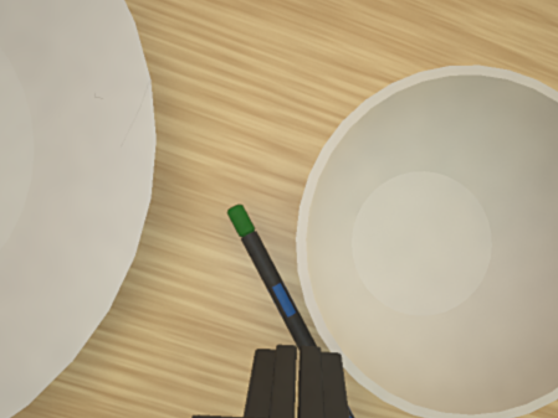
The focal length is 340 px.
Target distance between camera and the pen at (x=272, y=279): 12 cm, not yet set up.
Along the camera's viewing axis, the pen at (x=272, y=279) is 13 cm out.
